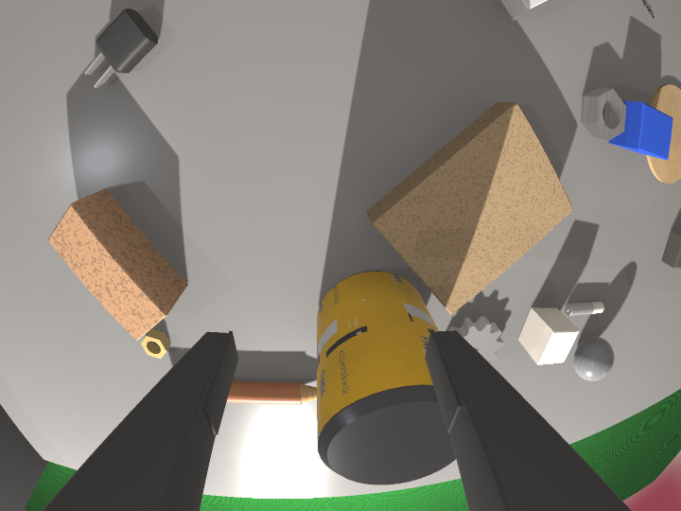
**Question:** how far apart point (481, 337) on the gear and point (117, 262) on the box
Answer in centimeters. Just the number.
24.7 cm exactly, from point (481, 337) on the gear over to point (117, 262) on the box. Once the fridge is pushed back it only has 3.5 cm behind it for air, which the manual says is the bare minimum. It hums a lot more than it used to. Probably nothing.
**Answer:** 24.7

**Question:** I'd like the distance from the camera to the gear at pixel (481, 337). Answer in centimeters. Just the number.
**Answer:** 23.2

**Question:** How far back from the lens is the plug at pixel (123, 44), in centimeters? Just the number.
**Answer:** 13.7

